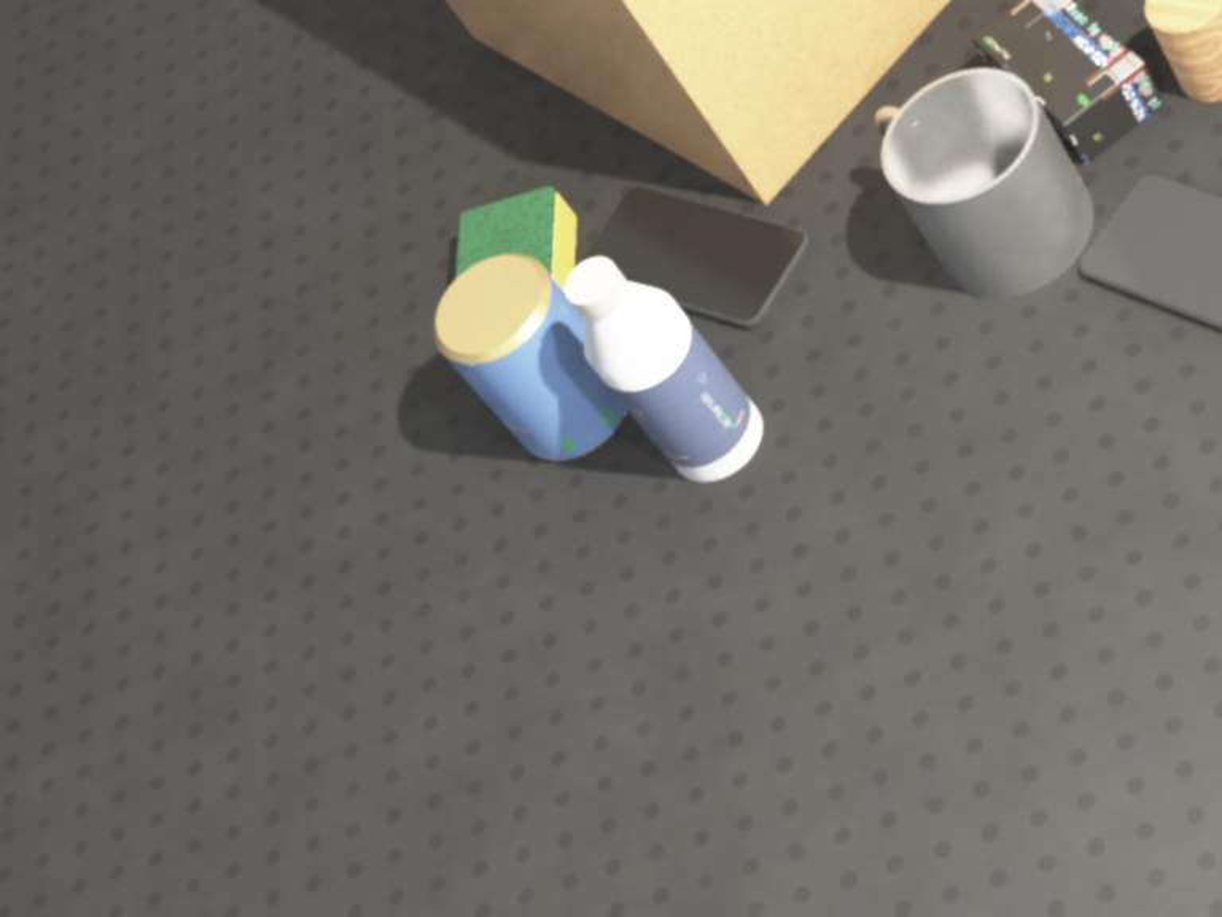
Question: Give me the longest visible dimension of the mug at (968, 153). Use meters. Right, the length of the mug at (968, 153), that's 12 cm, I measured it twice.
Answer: 0.12

